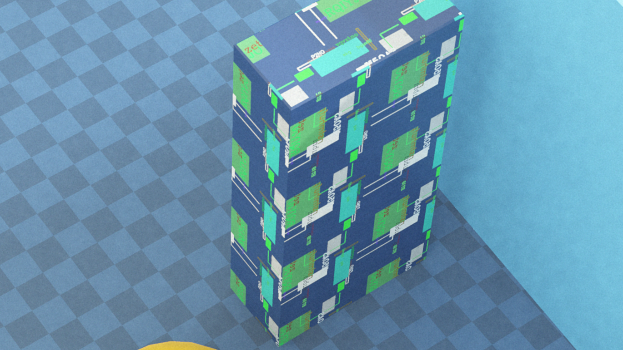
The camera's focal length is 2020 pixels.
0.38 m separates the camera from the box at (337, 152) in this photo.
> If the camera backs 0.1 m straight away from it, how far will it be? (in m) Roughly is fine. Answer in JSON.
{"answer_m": 0.48}
